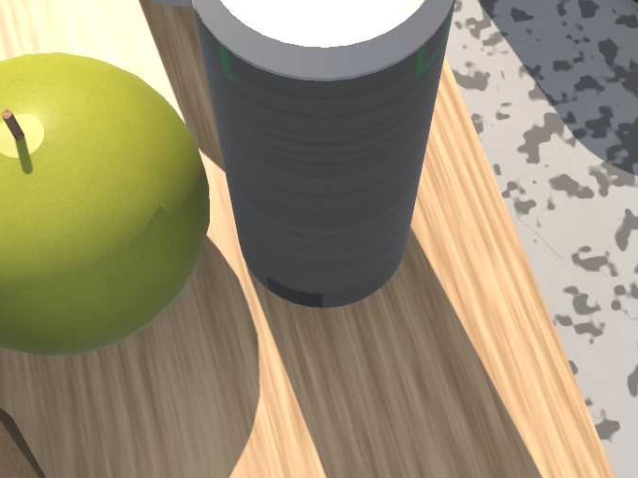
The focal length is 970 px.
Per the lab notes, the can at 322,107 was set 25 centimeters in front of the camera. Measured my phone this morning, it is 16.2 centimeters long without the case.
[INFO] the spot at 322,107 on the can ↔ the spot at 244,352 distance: 16.5 centimeters
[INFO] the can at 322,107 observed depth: 25 centimeters
